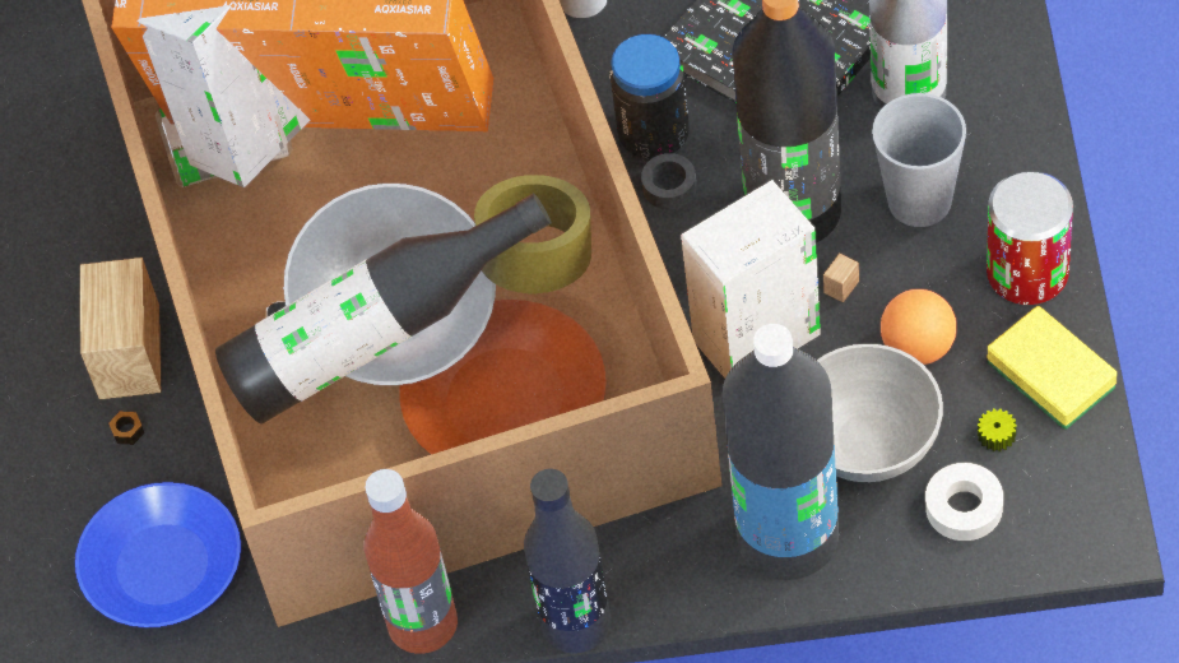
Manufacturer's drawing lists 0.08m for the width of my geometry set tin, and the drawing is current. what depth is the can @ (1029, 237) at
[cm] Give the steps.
Actual size: about 7.1 cm
Edge pixels: (988, 237), (1070, 239)
Size in pixels = sqrt((1070 - 988)^2 + (239 - 237)^2) = 82 px
Focal length: about 3370 px
Distance = focal length * actual size / size in pixels = 3370 * 7.1 / 82 = 291.8 cm
